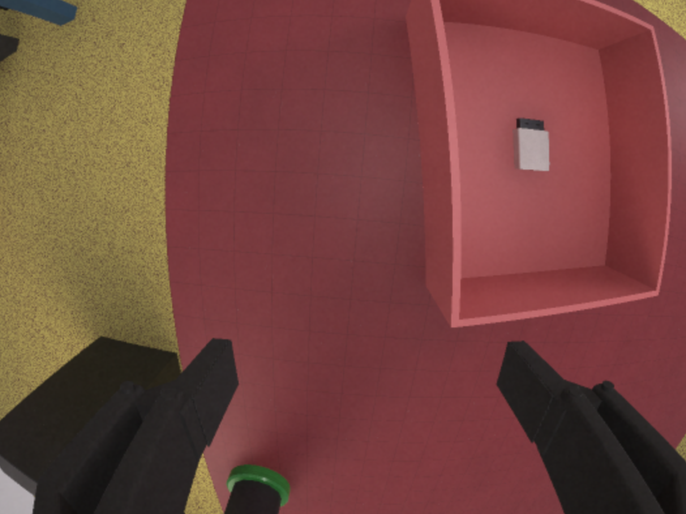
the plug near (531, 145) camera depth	23.3 cm.
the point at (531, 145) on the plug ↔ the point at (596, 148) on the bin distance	9.2 cm.
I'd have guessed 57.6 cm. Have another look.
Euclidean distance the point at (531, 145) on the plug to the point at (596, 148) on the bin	9.2 cm.
